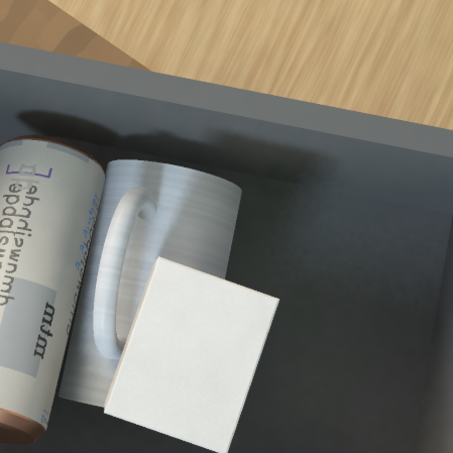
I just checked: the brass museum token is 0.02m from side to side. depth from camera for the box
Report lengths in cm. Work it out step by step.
True size ≈ 5.1 cm
Endpoints: (129, 334), (252, 376)
Size in pixels = √((252 - 129)² + (376 - 334)²) = 130 px
Focal length ≈ 1150 px
Distance from the camera = focal length × true size / size in pixels = 1150 × 5.1 / 130 = 45.1 cm
